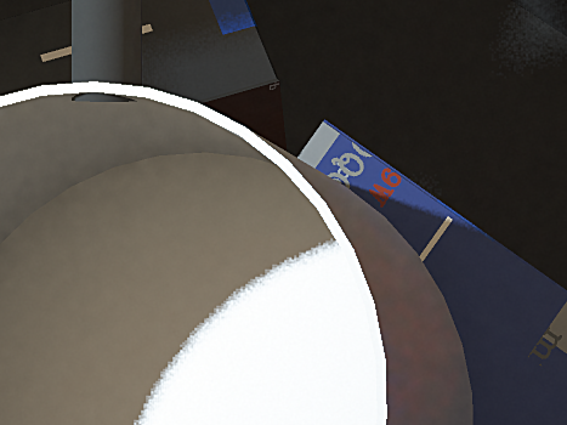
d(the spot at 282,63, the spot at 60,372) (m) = 0.26
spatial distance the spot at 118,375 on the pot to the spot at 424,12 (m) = 0.29
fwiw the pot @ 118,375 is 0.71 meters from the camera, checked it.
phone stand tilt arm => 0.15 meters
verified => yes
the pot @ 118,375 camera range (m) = 0.71
